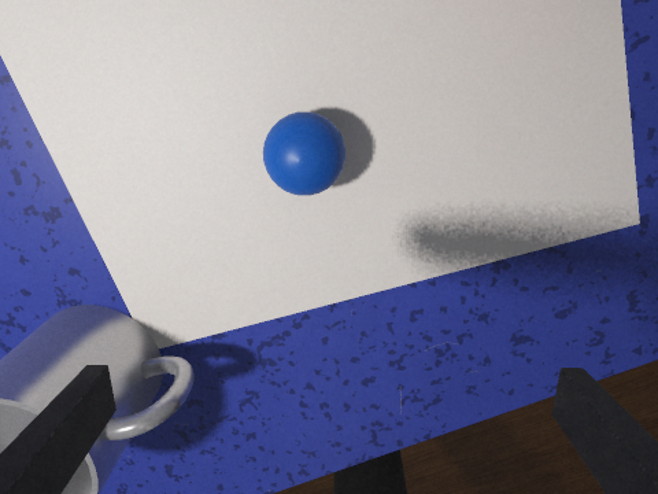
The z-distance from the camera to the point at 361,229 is 26 cm.
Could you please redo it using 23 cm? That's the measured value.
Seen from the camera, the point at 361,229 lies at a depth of 23 cm.
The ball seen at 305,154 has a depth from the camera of 18 cm.
